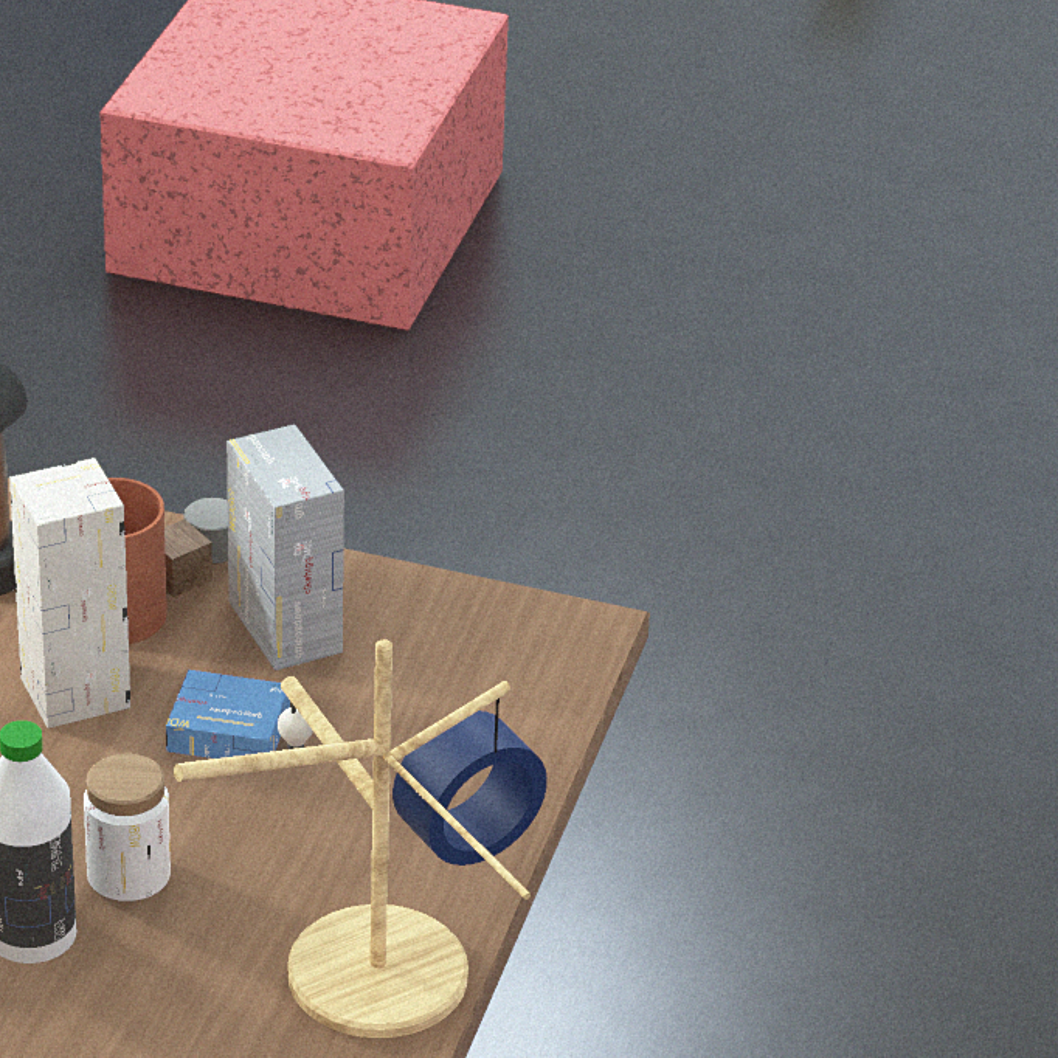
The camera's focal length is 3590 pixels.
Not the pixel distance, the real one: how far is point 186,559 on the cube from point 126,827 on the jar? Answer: approx. 0.39 m
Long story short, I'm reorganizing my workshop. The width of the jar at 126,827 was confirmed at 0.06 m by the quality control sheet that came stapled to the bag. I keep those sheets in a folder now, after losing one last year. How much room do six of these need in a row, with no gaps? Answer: 0.36 m
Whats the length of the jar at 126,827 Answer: approx. 0.11 m
